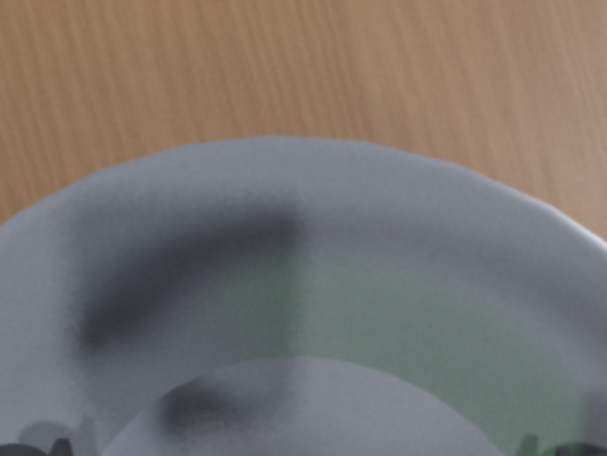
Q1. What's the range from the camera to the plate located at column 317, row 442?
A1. 5.9in

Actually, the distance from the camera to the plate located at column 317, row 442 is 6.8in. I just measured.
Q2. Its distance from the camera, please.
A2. 6.8in

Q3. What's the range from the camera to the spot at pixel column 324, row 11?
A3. 7.1in

